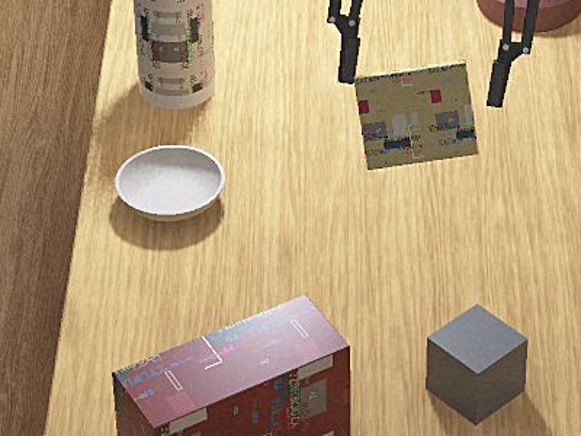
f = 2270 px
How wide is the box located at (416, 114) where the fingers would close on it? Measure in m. I'd estimate 0.08 metres.
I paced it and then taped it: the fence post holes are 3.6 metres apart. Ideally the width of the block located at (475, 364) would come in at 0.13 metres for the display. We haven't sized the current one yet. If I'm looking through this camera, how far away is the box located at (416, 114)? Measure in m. About 1.71 metres from the camera.
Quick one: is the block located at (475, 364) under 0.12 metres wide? yes
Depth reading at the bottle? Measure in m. I'd say 1.97 metres.
